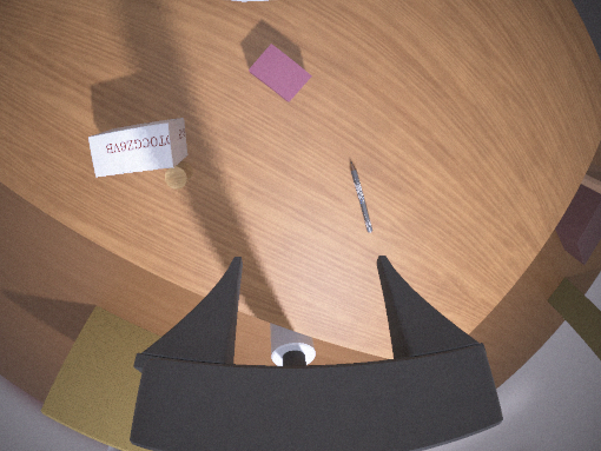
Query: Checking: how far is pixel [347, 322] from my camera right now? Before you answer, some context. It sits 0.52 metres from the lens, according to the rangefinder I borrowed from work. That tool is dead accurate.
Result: 0.52 metres
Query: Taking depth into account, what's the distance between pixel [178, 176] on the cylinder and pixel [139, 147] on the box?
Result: approximately 0.07 metres
